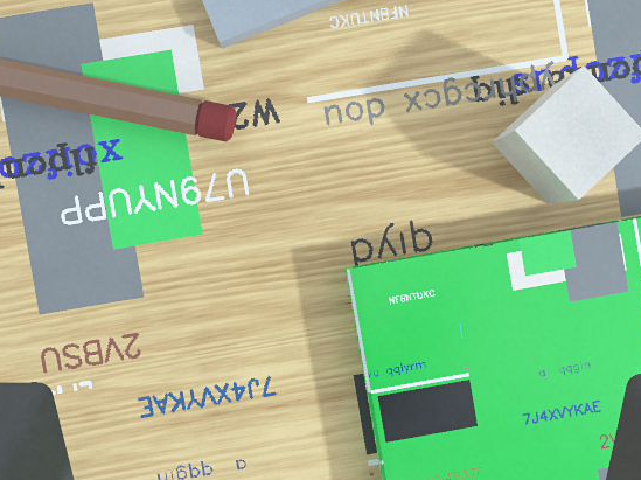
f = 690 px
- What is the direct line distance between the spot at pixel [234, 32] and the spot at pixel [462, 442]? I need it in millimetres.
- Roughly 130 mm.
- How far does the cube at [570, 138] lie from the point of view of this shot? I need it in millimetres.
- Maybe 174 mm.
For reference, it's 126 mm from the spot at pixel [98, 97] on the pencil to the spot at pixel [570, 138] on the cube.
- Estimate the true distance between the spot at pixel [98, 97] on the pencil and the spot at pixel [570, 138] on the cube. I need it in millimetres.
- I get 126 mm.
